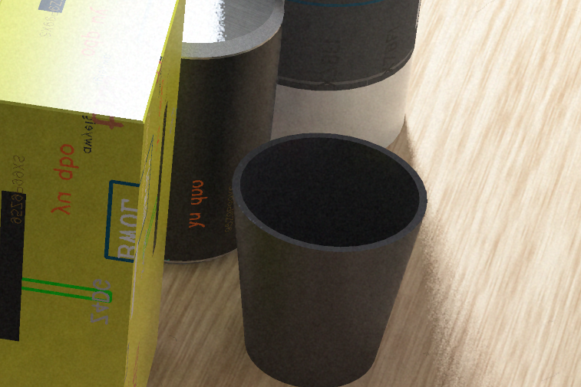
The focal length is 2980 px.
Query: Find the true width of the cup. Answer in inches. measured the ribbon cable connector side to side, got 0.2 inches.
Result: 2.6 inches
